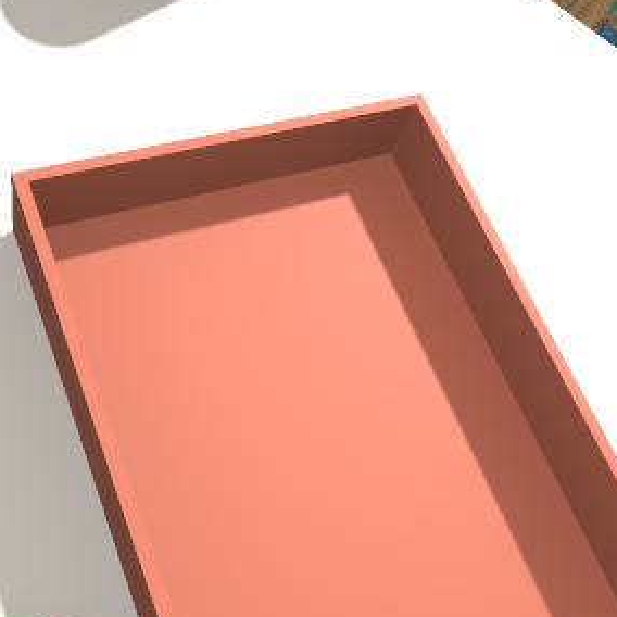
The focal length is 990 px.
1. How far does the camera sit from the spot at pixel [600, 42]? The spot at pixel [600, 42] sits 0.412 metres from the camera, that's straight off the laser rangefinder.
0.412 metres, going by the figure you gave.
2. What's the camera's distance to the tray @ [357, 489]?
Depth: 0.294 metres.
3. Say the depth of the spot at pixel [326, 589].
The camera is 0.279 metres from the spot at pixel [326, 589].
